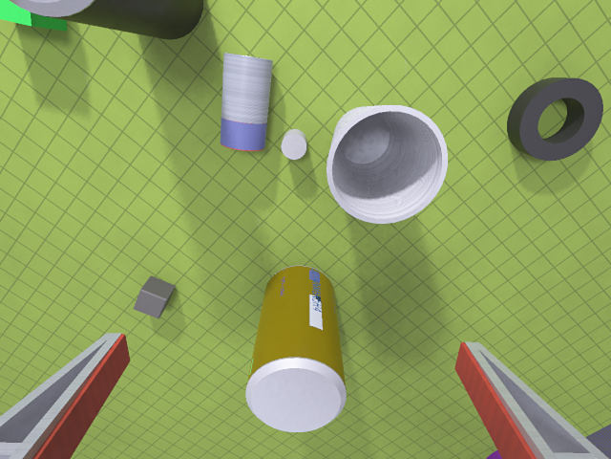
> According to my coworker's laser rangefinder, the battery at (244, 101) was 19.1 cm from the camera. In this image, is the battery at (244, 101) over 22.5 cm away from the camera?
nope
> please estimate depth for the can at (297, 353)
about 17.9 cm
